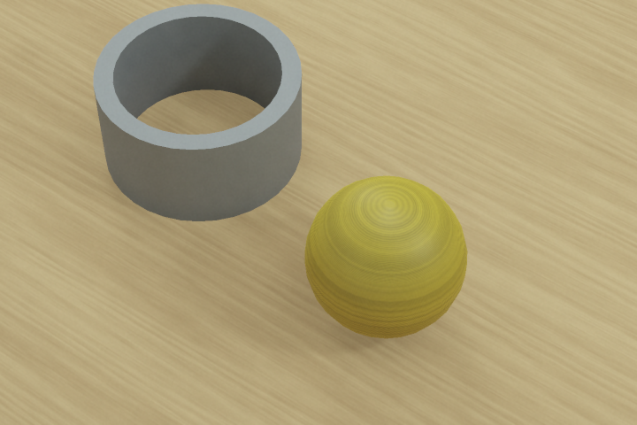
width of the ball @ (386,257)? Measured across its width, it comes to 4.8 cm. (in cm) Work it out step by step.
Actual span ~ 4.8 cm (as stated)
So the width is 4.8 cm.
